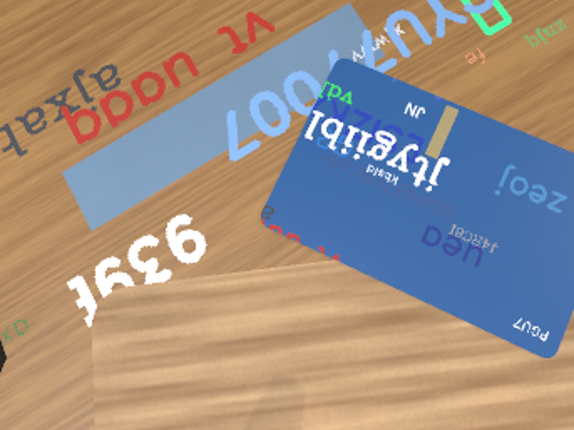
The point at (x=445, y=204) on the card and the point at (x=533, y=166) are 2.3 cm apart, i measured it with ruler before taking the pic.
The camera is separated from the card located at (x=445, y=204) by 16.1 cm.
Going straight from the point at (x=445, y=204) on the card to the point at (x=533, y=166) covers 2.3 cm.
